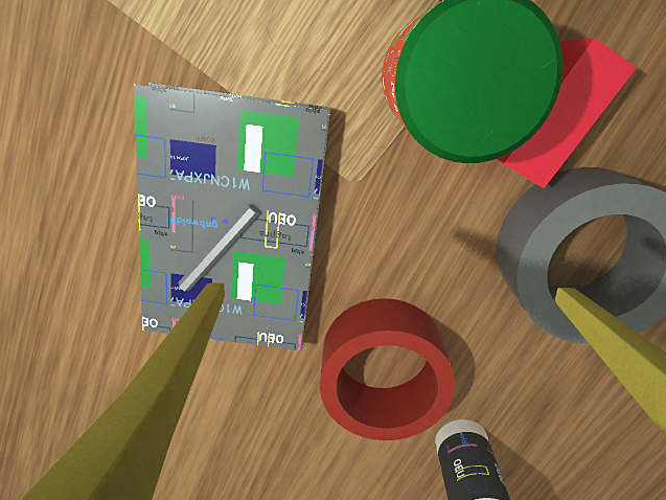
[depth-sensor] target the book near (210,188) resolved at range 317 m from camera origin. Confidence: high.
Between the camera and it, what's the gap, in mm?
That 317 m doesn't fit this picture. I'd estimate 317 millimeters.
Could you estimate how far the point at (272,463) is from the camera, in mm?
approximately 444 millimeters
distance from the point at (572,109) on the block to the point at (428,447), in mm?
approximately 312 millimeters
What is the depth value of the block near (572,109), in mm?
approximately 273 millimeters
